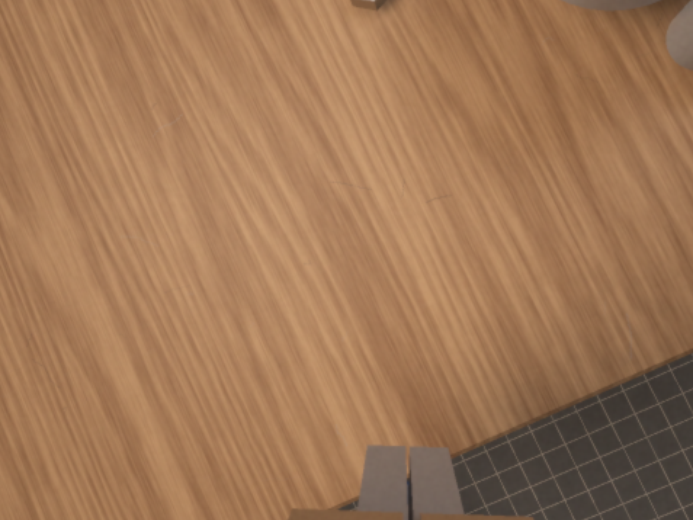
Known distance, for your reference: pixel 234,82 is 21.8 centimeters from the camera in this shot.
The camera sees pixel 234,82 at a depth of 21.8 centimeters.
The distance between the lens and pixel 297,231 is 21.4 centimeters.
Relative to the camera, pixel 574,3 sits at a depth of 19.3 centimeters.
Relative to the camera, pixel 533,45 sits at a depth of 19.7 centimeters.
